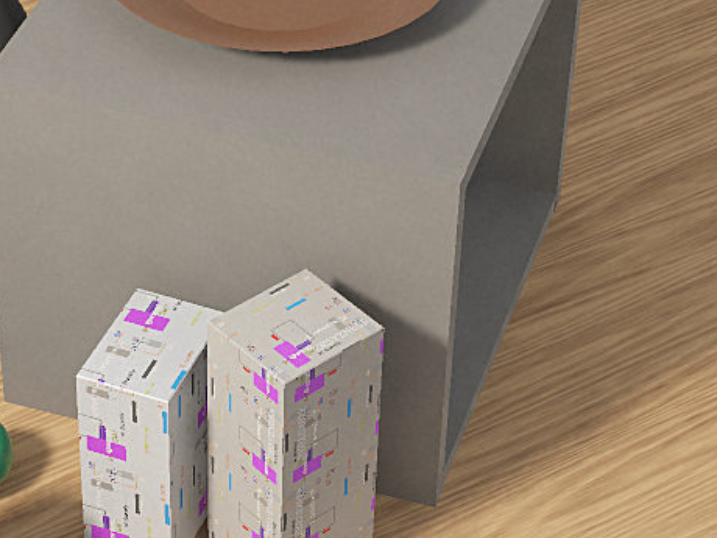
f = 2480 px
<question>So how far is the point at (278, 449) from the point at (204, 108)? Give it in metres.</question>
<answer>0.21</answer>
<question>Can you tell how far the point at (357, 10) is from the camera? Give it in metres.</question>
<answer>1.57</answer>
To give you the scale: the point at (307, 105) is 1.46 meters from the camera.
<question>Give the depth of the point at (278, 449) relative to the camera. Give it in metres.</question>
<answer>1.42</answer>
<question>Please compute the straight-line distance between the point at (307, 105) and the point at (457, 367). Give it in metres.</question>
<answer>0.27</answer>
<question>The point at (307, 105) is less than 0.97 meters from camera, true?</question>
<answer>No.</answer>
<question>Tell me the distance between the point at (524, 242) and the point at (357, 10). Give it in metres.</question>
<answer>0.29</answer>
